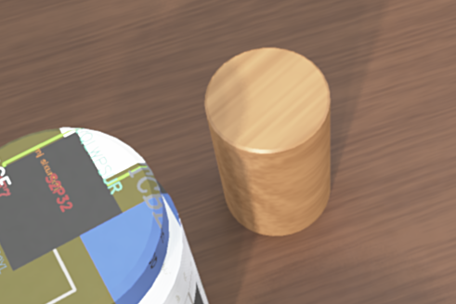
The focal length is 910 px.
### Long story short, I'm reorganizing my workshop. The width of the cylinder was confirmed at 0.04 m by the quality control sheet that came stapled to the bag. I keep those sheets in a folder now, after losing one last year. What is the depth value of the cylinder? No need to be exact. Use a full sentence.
The distance between the lens and the cylinder is 0.3 m.

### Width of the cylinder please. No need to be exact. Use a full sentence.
The cylinder has a width of 0.04 m.

